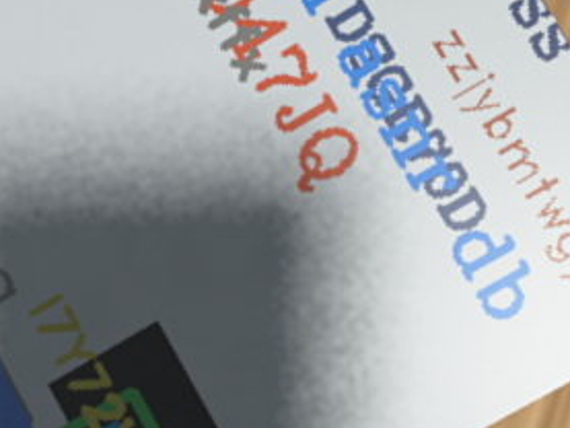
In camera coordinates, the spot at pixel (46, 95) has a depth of 13 centimeters.
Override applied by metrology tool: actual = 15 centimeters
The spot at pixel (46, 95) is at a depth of 15 centimeters.
